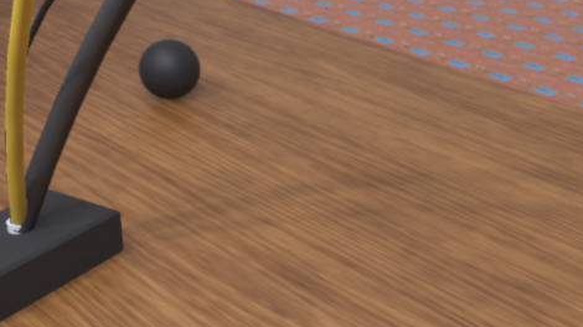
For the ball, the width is 4.8 cm.
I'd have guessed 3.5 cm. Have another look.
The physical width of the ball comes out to 4.8 cm.
